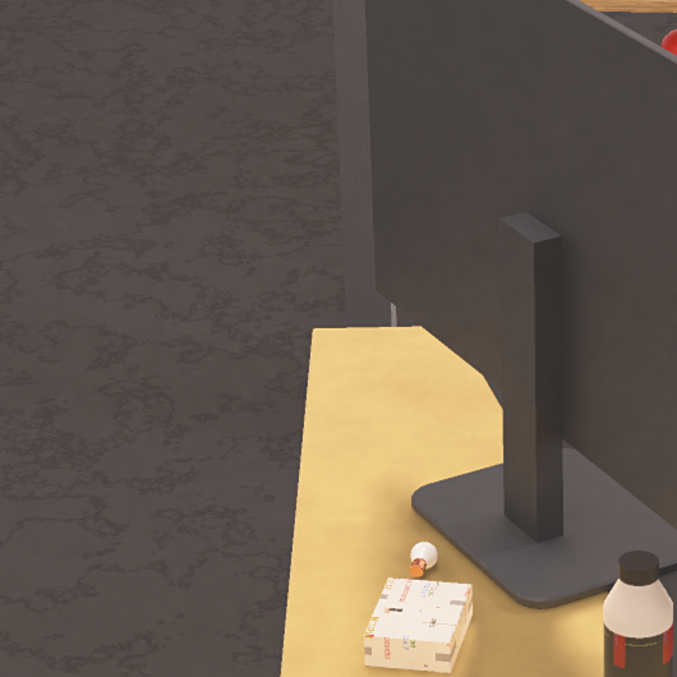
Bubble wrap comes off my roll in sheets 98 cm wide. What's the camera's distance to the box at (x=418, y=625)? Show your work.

Physical size ≈ 7.4 cm
Edge pixels: (370, 620), (466, 629)
Size in the image = √((466 - 370)² + (629 - 620)²) = 96 px
Focal length ≈ 3060 px
Distance from the camera = focal length × physical size / size in the image = 3060 × 7.4 / 96 = 235.9 cm
